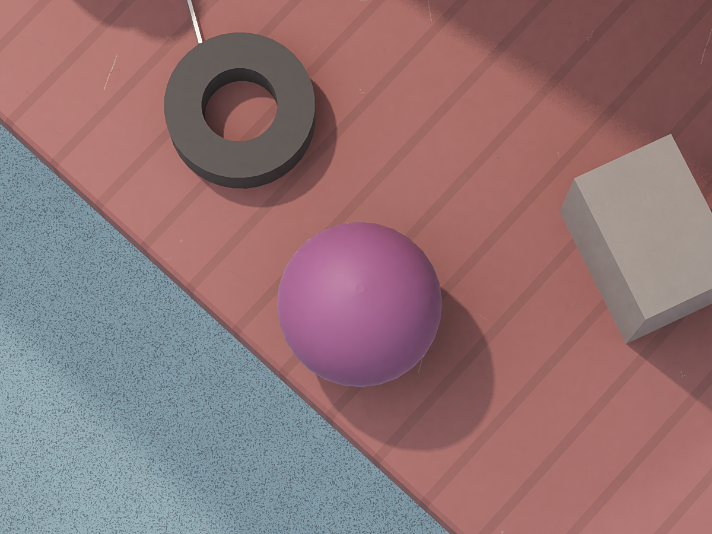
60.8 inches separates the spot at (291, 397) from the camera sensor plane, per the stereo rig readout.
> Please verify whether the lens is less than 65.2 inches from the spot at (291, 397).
Yep
